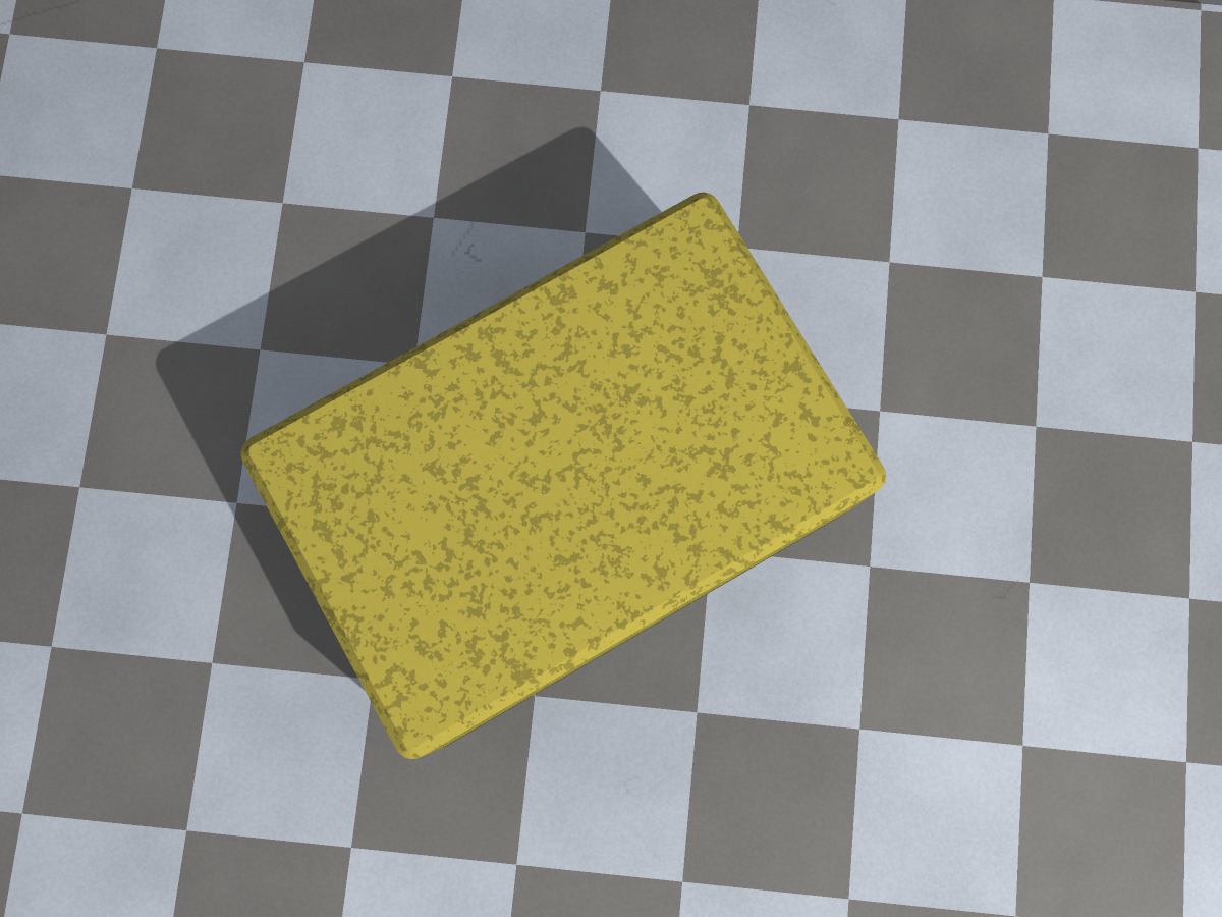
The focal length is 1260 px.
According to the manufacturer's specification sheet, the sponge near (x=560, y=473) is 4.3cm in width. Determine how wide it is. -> 4.3cm
